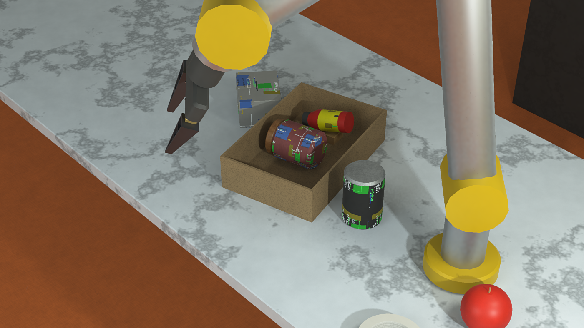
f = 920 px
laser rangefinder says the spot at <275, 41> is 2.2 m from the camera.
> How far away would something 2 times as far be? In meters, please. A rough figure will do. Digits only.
4.4
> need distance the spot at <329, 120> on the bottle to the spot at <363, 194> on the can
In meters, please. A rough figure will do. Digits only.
0.3
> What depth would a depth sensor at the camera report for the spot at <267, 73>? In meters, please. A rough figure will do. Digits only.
2
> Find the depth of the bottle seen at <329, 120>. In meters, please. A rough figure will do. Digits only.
1.8
